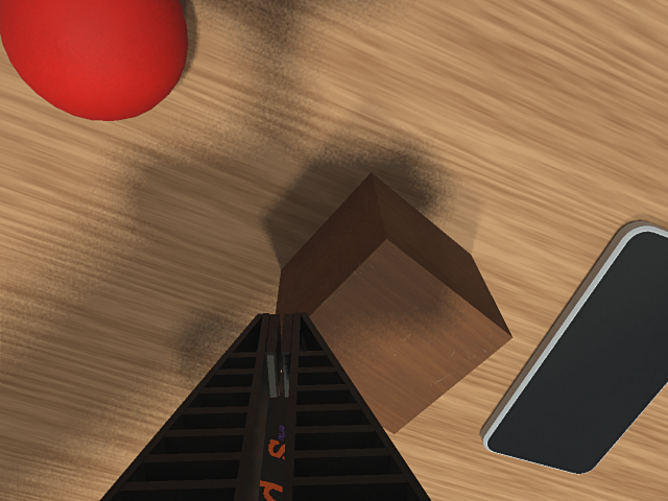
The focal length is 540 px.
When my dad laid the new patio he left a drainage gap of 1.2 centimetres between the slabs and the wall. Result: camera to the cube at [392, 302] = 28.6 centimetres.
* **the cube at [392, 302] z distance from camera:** 28.6 centimetres.
